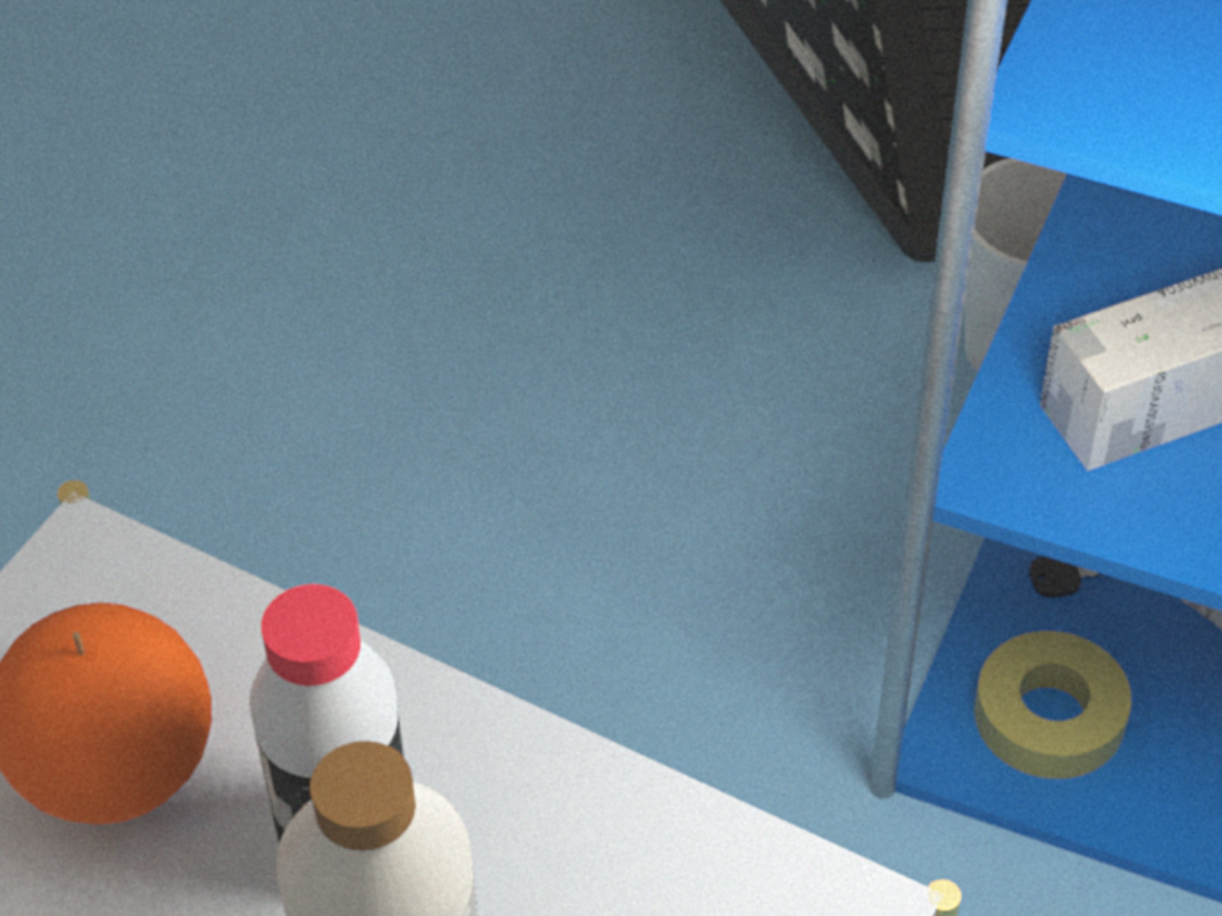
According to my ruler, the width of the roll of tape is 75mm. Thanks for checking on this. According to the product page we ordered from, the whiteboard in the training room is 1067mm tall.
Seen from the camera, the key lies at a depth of 1314mm.
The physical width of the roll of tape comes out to 75mm.
